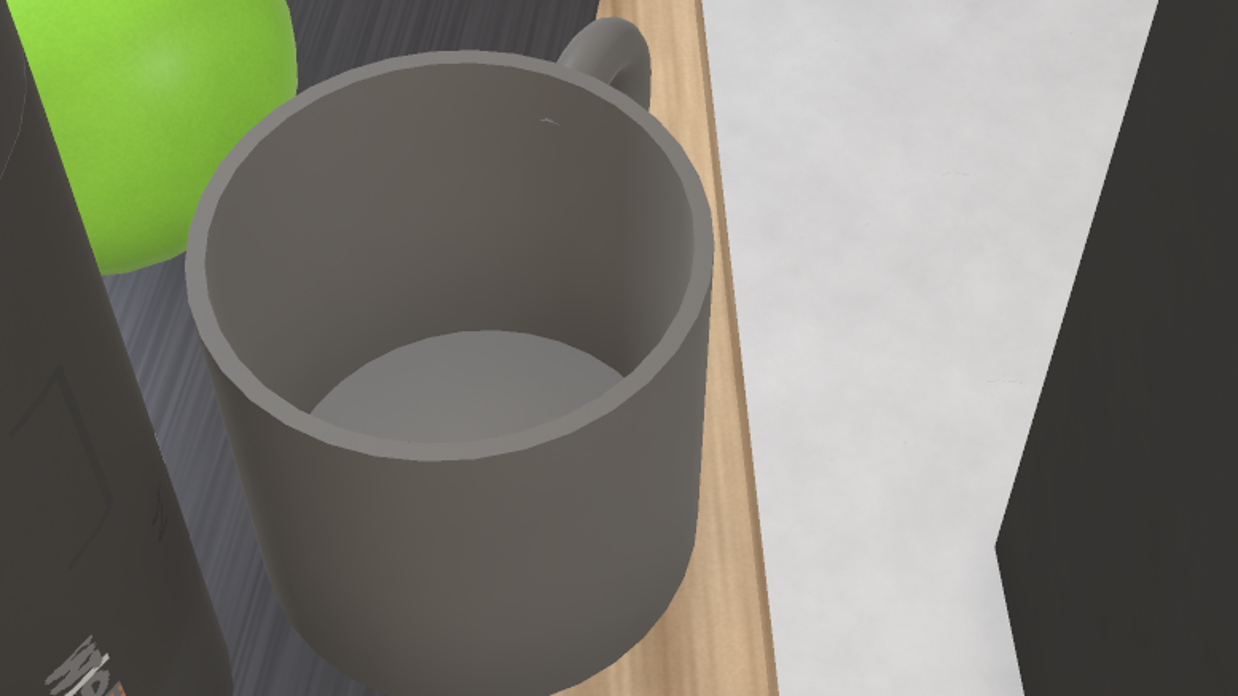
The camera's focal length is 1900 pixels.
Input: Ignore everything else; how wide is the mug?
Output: 3 in
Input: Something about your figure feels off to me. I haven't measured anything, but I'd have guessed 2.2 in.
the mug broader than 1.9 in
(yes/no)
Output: yes
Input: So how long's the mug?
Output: 4.4 in
